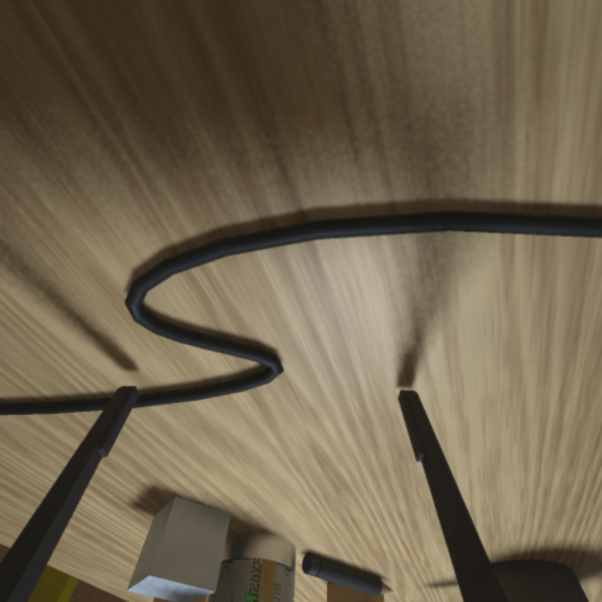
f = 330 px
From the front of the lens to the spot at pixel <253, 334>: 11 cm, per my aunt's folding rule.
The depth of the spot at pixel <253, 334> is 11 cm.
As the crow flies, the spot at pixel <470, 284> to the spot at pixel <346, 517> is 16.4 cm.
